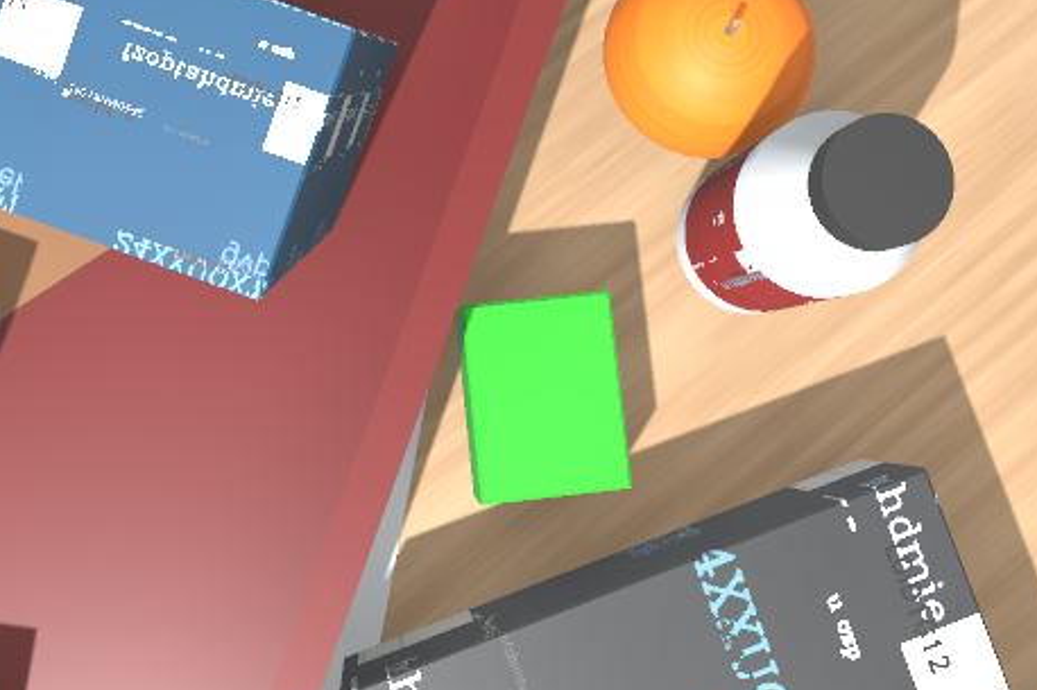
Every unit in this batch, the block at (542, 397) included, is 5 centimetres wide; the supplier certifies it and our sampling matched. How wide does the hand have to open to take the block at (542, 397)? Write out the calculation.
Physical span ≈ 5.0 cm (your figure)
Answer: 5.0 cm
